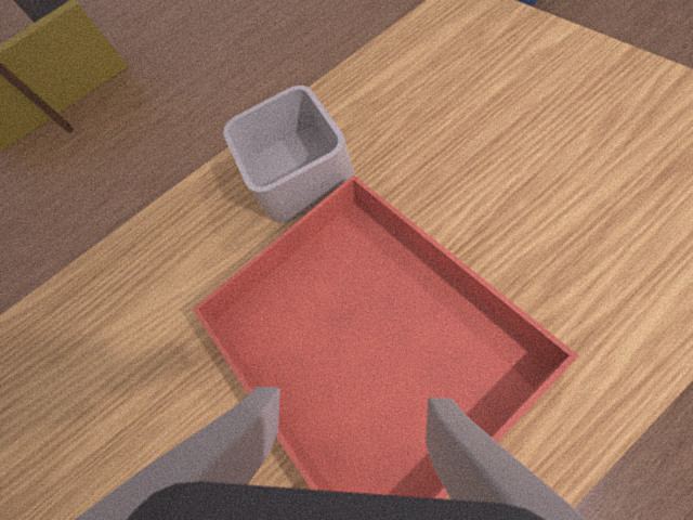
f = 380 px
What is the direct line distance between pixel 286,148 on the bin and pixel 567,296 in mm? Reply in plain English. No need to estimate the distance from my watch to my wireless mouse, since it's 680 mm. roughly 431 mm
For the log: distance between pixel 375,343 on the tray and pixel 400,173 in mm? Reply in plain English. Roughly 239 mm.
